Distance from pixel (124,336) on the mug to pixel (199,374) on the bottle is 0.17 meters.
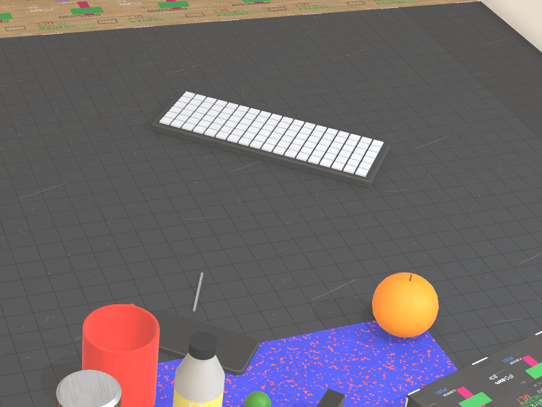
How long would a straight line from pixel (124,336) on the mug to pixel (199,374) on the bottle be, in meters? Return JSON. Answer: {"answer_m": 0.17}
